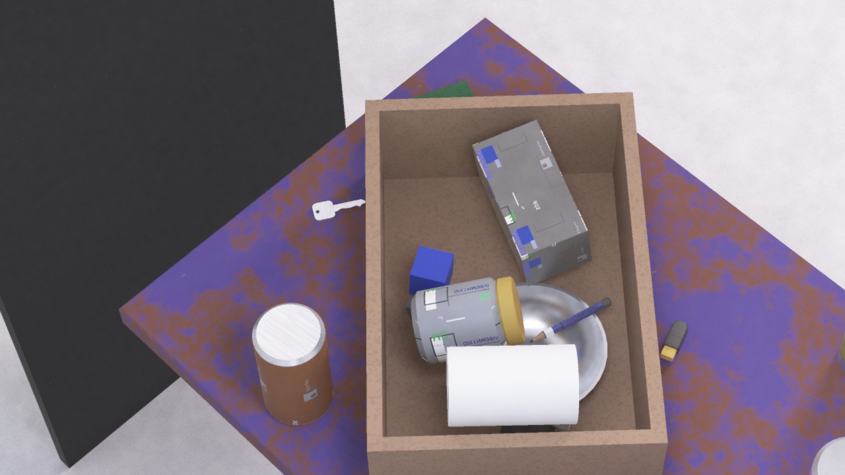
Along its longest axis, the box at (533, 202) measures 14 centimeters.
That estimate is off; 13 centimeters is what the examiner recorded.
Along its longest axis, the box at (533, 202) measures 13 centimeters.
